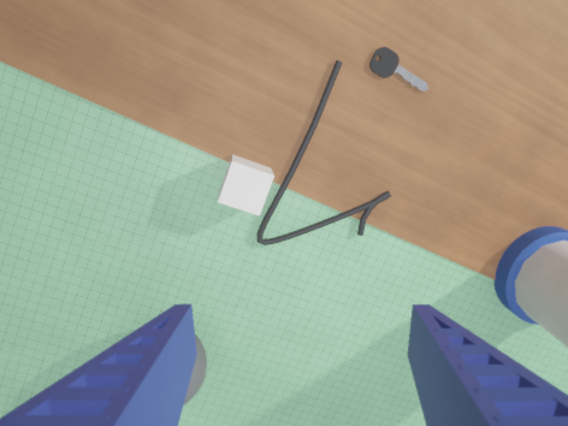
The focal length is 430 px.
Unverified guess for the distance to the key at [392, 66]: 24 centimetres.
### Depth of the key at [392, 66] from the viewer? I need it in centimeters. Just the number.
32.5

